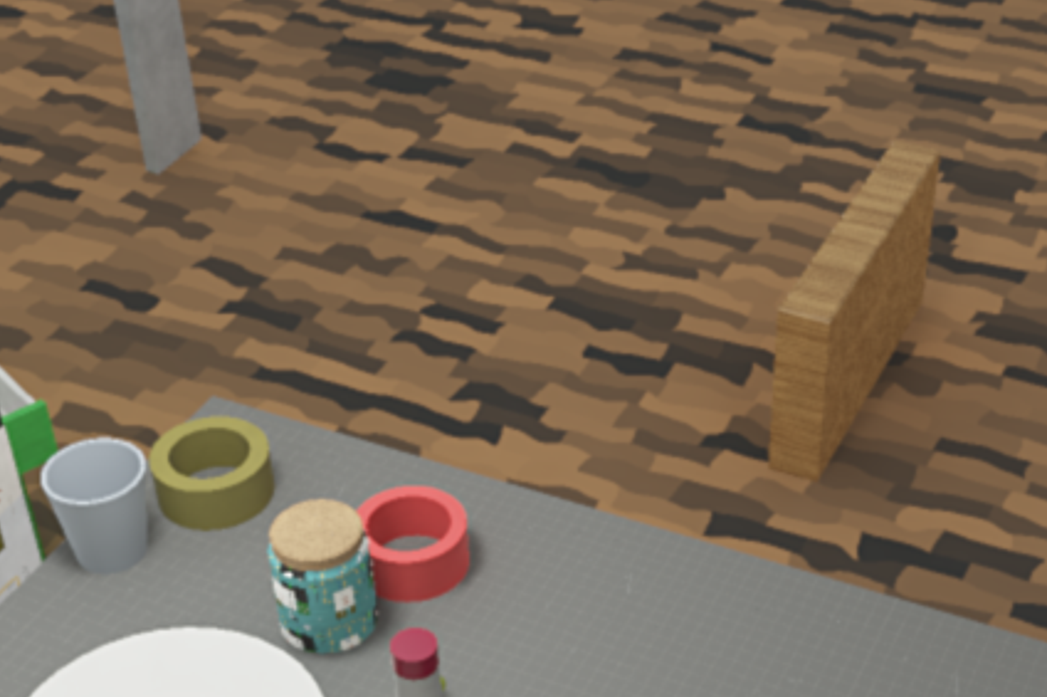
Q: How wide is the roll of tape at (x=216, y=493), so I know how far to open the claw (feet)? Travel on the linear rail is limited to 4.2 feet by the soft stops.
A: 0.4
